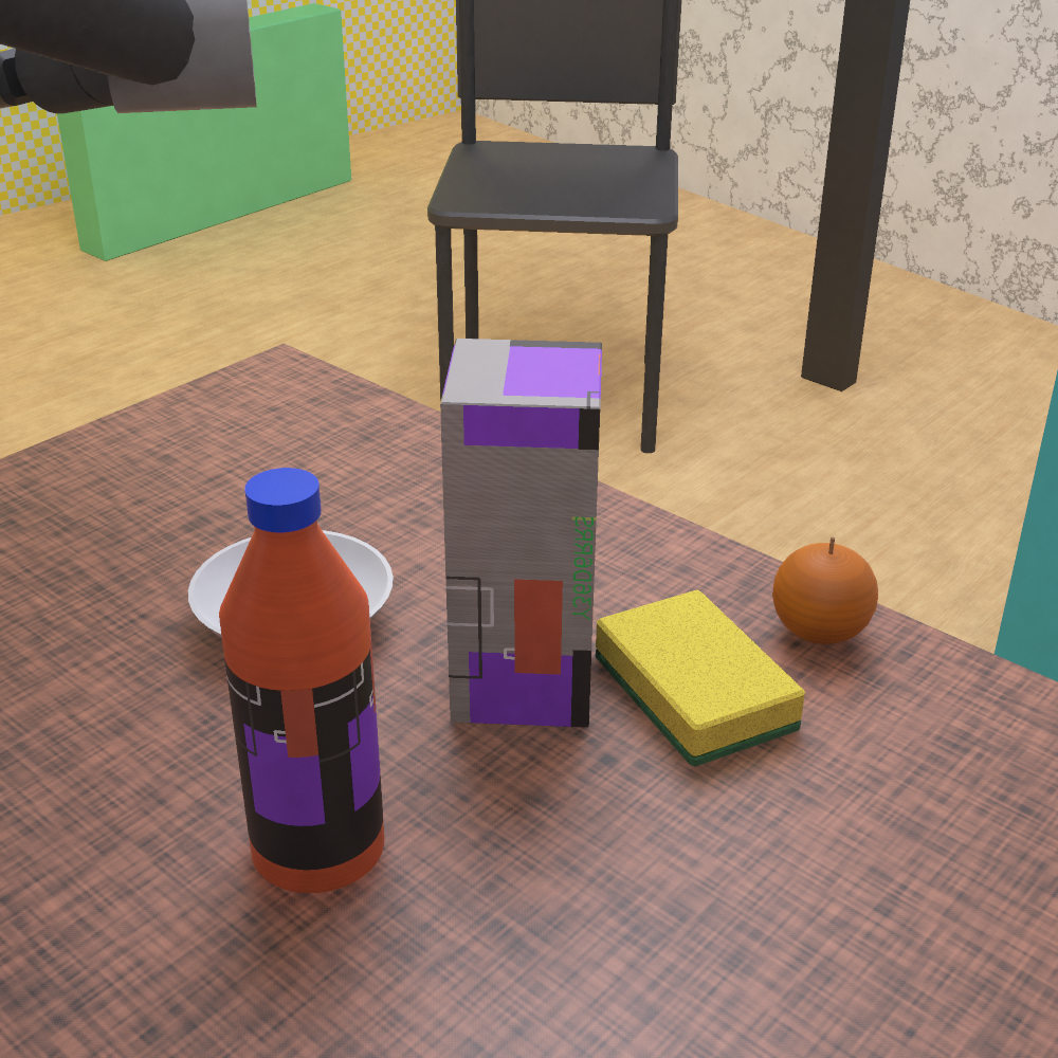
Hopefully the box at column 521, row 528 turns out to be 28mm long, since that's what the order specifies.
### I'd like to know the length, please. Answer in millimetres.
203mm.

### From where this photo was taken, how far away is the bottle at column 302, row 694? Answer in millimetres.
603mm.

